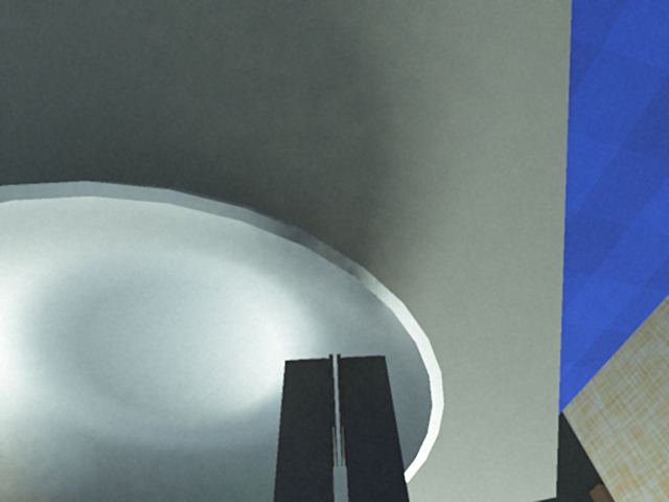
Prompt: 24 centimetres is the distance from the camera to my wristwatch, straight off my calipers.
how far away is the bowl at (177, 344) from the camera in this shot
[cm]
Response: 14.5 cm

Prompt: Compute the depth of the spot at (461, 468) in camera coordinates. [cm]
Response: 21.3 cm

